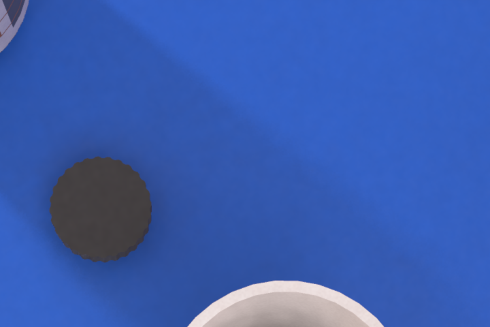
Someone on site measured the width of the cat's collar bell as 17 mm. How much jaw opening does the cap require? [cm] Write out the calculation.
Depth ≈ 46.5 cm
Endpoints: (49, 209), (151, 209)
Apparent size = 151 - 49 = 102 px
Focal length ≈ 1420 px
Actual size = depth * apparent size / focal length = 46.5 * 102 / 1420 = 3.3 cm
